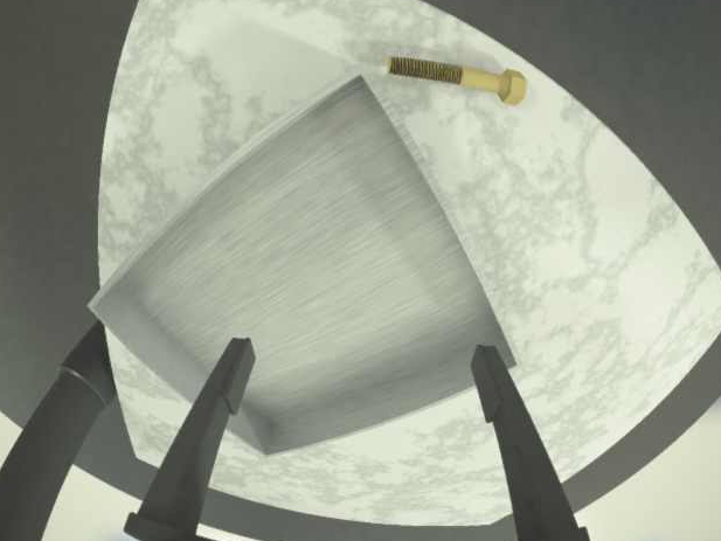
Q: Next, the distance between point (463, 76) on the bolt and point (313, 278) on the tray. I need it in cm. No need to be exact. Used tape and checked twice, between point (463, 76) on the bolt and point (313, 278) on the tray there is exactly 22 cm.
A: 22 cm
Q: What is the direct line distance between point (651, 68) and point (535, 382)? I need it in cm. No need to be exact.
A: 161 cm
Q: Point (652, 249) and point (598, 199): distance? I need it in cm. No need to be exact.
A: 13 cm
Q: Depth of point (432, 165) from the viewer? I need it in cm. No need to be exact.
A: 26 cm
